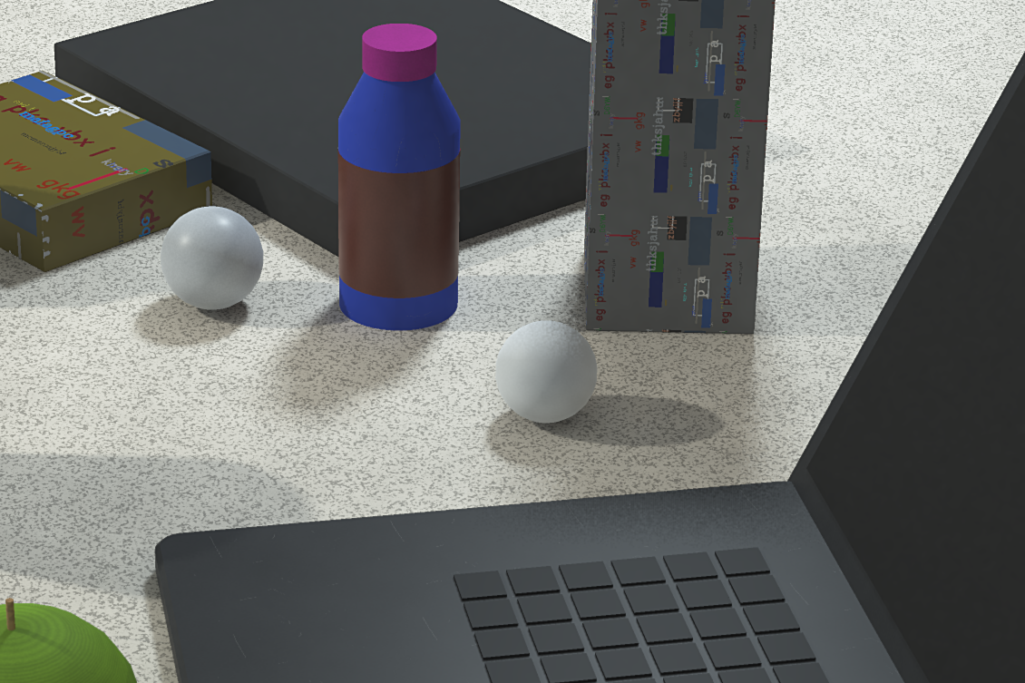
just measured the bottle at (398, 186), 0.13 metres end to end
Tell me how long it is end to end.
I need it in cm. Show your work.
Real span = 13.0 cm (your figure)
Answer: 13.0 cm
